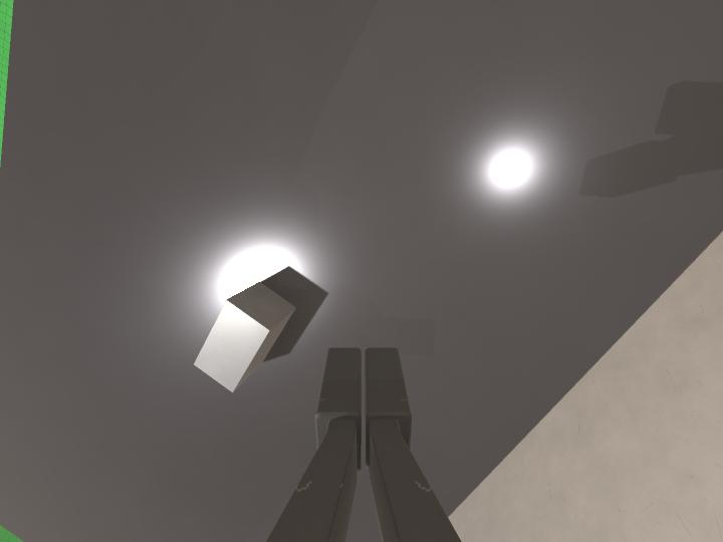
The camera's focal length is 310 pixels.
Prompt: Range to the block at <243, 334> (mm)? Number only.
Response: 220

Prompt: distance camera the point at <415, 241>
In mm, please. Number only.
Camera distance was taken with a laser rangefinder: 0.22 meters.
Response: 220

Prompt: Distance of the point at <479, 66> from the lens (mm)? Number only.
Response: 185

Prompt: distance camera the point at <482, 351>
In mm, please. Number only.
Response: 230

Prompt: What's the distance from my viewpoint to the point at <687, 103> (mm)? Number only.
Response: 169

